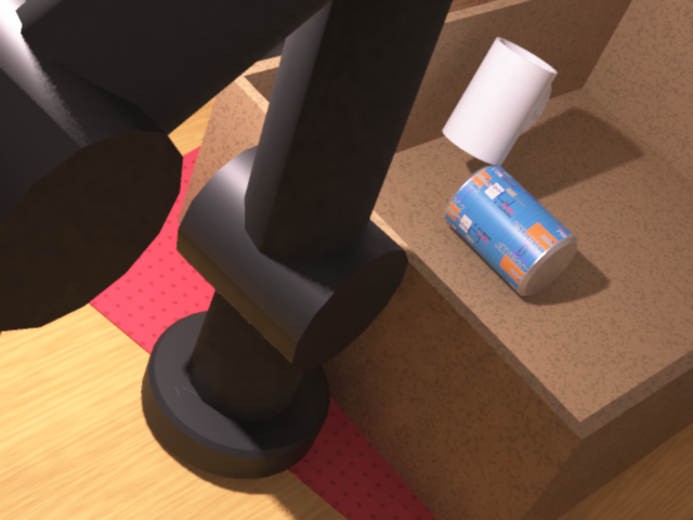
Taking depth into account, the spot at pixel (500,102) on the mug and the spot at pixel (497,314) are 7.7 inches apart.
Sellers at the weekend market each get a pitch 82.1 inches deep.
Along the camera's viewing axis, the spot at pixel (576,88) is 56.7 inches out.
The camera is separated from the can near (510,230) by 44.1 inches.
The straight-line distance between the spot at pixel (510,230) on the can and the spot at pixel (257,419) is 13.1 inches.
